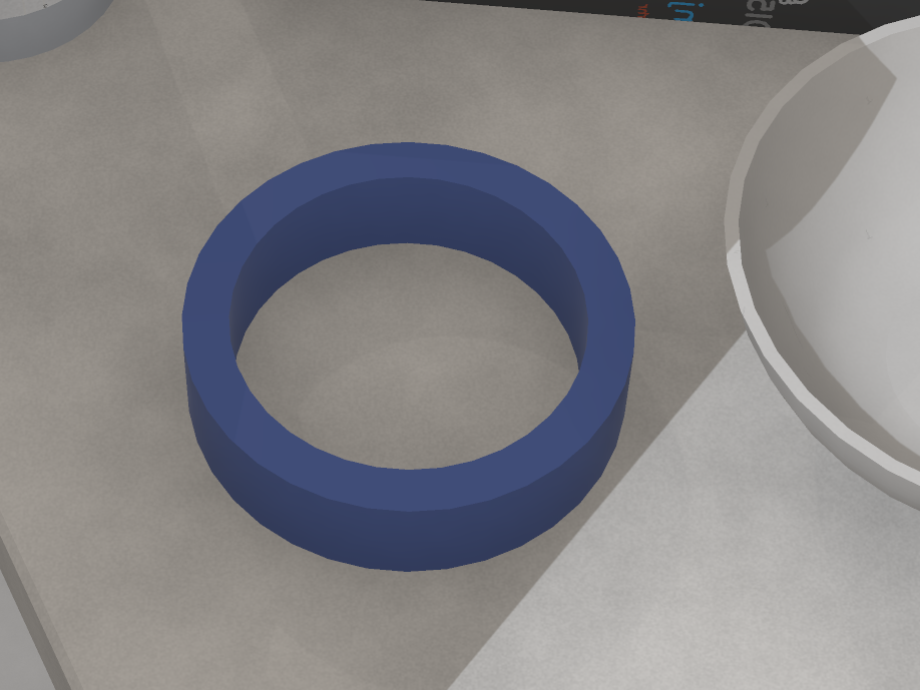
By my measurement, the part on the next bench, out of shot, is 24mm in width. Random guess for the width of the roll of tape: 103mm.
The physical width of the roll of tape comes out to 94mm.
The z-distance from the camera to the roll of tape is 602mm.
